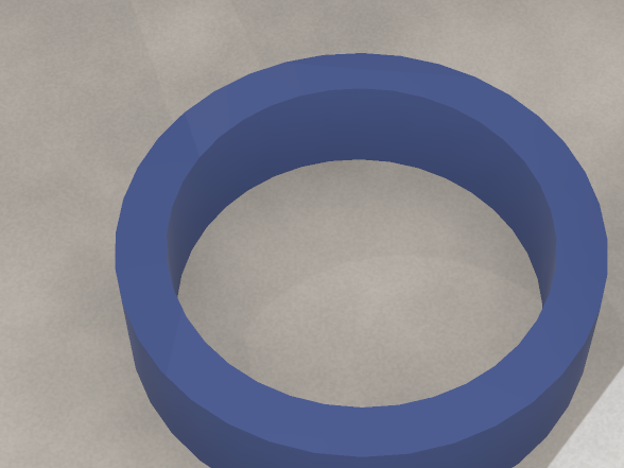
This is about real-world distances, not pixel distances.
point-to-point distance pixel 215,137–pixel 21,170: 5.2 centimeters.
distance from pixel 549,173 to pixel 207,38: 9.7 centimeters.
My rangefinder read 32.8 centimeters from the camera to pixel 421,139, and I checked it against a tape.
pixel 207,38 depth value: 35.9 centimeters.
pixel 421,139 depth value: 32.8 centimeters.
